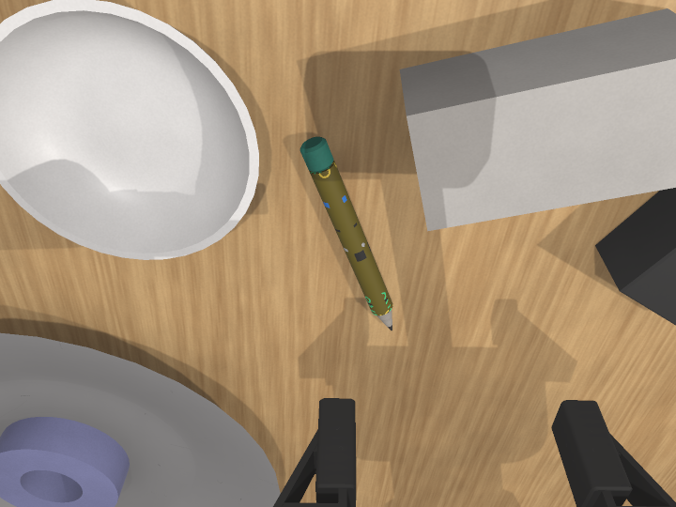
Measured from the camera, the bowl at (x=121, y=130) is 8 in away.
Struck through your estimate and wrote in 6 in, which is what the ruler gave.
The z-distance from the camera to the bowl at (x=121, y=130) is 6 in.
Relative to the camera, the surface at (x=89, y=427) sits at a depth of 9 in.
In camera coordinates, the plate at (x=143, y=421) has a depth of 9 in.
